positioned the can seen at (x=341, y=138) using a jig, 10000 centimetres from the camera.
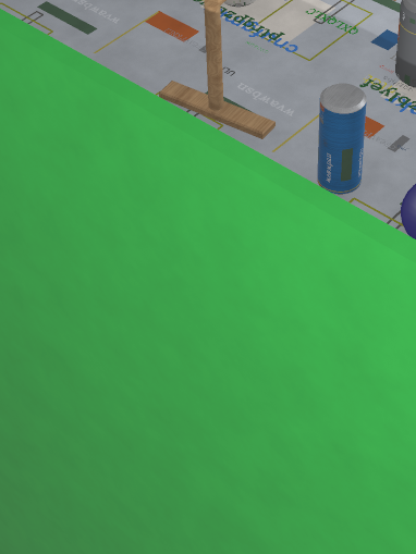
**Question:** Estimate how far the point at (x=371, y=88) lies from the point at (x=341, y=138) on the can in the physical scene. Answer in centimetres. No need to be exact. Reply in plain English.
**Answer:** Just about 23 centimetres.

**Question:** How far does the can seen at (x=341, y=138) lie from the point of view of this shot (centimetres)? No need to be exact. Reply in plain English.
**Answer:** About 142 centimetres, going by the photo. Is 10000 centimetres a typo?

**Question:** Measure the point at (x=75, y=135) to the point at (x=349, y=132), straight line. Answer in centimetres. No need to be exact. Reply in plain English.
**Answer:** The distance is about 39 centimetres.

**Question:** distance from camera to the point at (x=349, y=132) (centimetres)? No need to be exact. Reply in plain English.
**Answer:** 141 centimetres, roughly.

